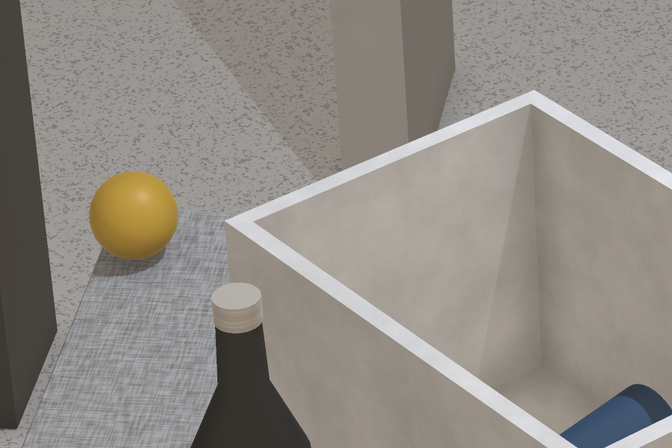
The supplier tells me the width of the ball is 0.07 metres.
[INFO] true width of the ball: 0.07 metres
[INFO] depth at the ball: 3.17 metres
